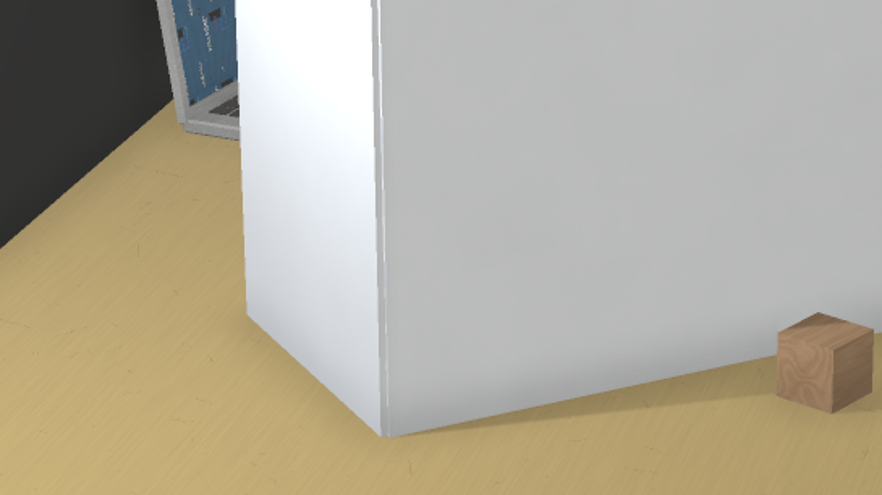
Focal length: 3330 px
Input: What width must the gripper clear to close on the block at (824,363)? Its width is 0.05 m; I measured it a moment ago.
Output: 0.05 m
